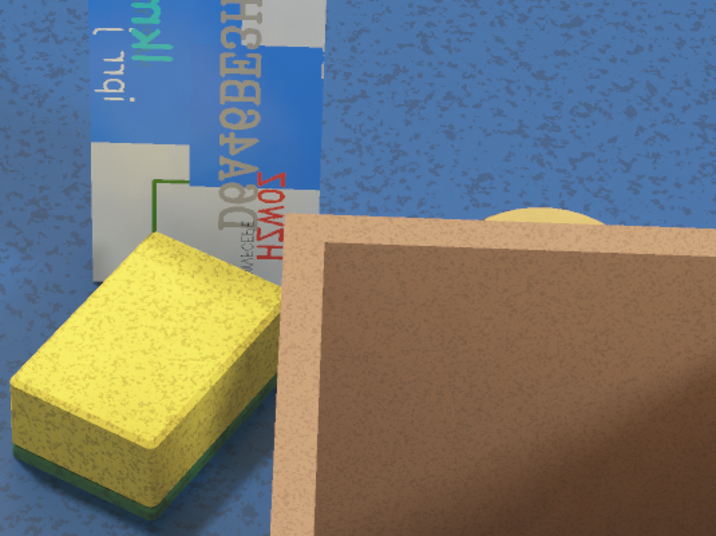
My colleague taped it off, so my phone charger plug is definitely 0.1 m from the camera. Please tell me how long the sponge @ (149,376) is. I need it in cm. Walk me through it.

Distance from the camera ≈ 155.9 cm
Edge pixels: (57, 478), (244, 270)
Size in the image = √((244 − 57)² + (478 − 270)²) = 280 px
Focal length ≈ 4280 px
Actual size = distance from the camera × size in the image / focal length = 155.9 × 280 / 4280 = 10.2 cm
